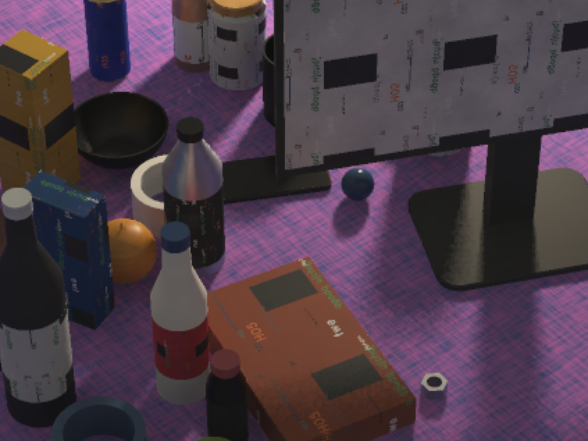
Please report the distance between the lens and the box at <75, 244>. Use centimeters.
230 cm.

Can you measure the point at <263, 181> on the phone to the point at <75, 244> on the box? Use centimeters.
33 cm.

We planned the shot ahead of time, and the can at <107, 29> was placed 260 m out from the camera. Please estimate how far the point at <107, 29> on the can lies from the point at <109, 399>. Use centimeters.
59 cm.

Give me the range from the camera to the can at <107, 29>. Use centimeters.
It looks closer to 265 cm, so I'd double-check that 260 m.

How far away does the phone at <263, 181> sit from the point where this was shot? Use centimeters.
255 cm.

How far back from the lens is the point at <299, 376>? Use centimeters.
228 cm.

